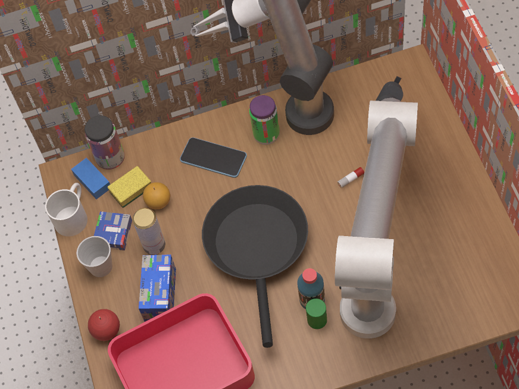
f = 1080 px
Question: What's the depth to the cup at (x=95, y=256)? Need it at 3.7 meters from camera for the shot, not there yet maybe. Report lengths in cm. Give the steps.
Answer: Real size ≈ 9.1 cm
Edge pixels: (82, 240), (111, 269)
Apparent size = √((111 − 82)² + (269 − 240)²) = 41 px
Depth = focal length × real size / apparent size = 1080 × 9.1 / 41 = 239.7 cm
